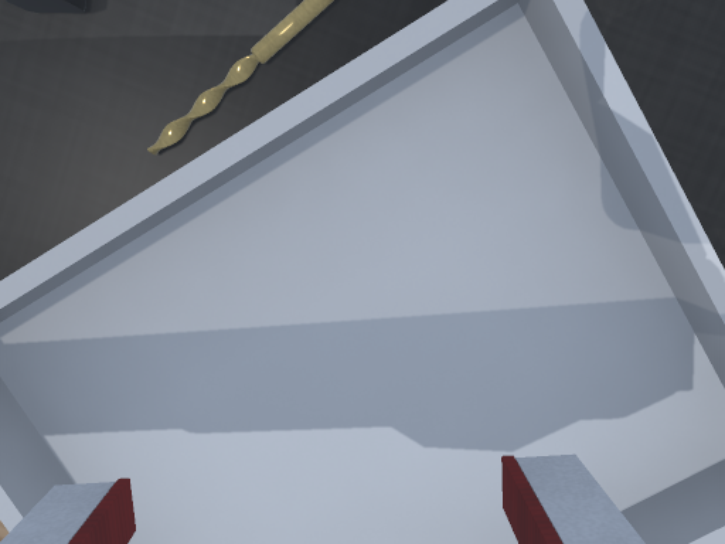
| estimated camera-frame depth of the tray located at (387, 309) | 6 in |
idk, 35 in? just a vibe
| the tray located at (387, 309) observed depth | 6 in |
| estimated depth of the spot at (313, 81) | 6 in |
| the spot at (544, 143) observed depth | 6 in |
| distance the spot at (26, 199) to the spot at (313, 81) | 3 in |
